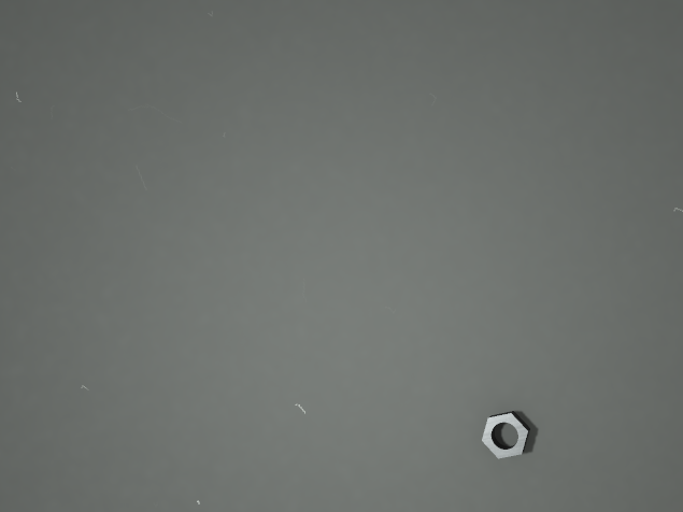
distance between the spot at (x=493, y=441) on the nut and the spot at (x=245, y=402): 11.1 cm.
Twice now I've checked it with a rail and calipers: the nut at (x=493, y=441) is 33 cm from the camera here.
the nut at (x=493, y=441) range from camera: 33 cm.
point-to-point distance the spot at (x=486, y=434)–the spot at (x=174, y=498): 14.7 cm.
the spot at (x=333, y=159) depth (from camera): 36.7 cm.
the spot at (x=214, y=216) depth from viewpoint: 38.4 cm.
